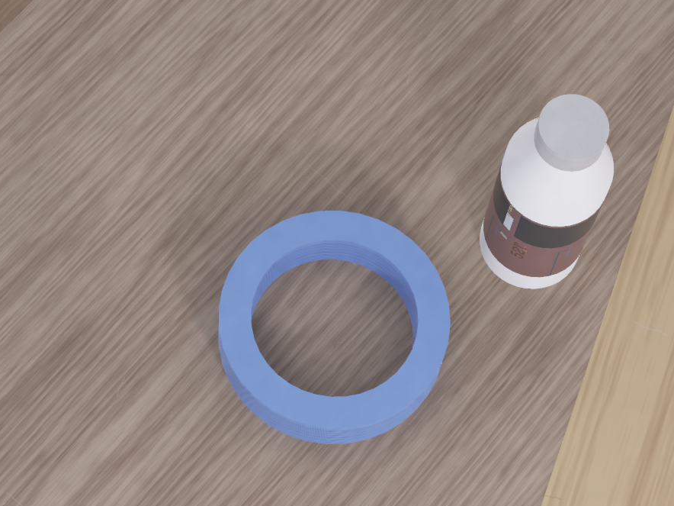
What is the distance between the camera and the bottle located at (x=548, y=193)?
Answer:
approximately 88.7 centimeters
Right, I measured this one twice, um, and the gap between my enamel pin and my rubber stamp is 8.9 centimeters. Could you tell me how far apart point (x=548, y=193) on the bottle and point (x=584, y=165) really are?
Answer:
approximately 2.3 centimeters
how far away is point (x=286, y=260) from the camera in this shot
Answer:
approximately 95.7 centimeters
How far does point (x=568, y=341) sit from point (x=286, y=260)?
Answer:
approximately 13.7 centimeters
